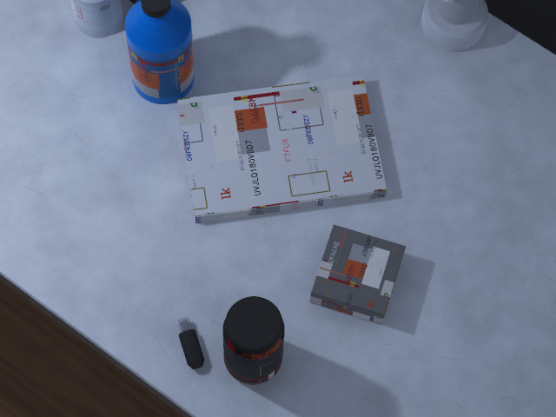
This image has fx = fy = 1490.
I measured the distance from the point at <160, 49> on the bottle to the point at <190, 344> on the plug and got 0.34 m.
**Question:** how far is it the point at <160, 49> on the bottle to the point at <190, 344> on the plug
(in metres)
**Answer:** 0.34 m

